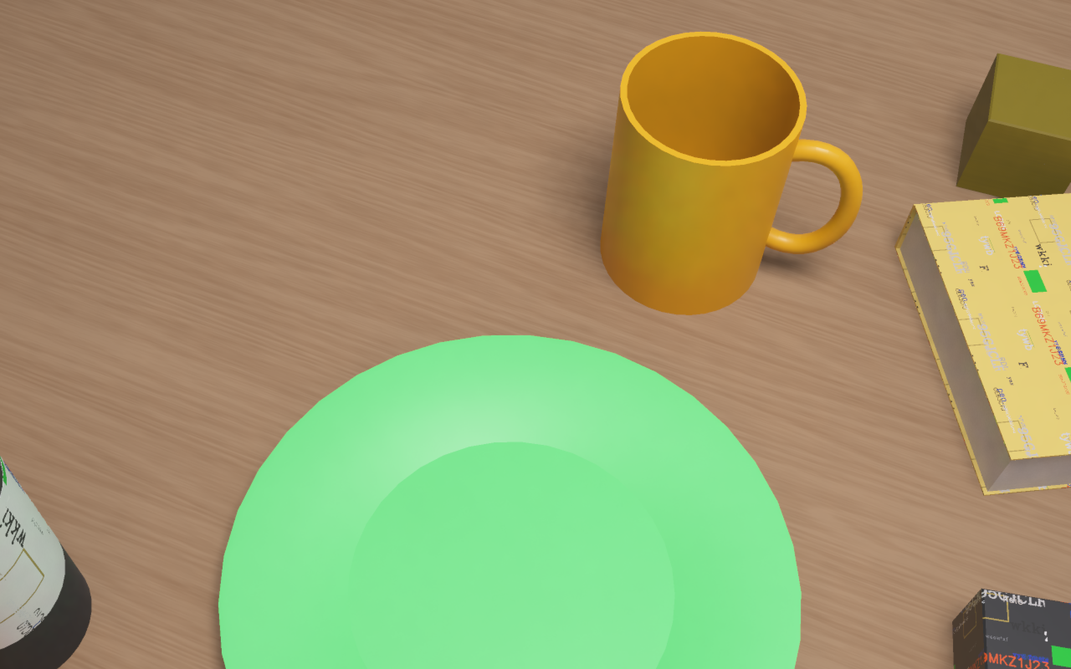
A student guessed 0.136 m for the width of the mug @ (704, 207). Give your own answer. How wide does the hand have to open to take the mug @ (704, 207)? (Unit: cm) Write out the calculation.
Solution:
Depth ~ 56.7 cm
Opposite edges: (603, 225), (806, 105)
Span in pixels = sqrt((806 - 603)**2 + (225 - 105)**2) = 236 px
Focal length ~ 1210 px
Actual span = depth * span in pixels / focal length = 56.7 * 236 / 1210 = 11.1 cm
